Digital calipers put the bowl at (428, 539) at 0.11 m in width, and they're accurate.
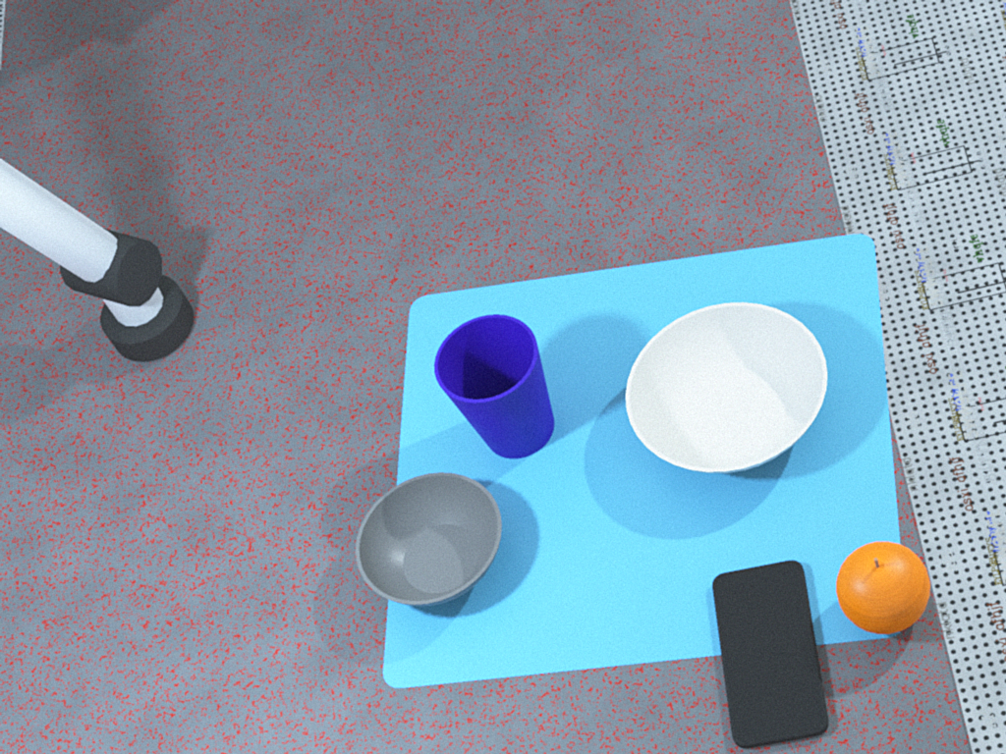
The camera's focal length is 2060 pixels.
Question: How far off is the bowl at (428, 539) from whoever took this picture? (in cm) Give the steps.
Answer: Physical span ≈ 11.0 cm (from the question)
Edges: (377, 592), (482, 487)
Apparent span = √((482 − 377)² + (592 − 487)²) = 148 px
Distance = focal length × physical span / apparent span = 2060 × 11.0 / 148 = 153.1 cm
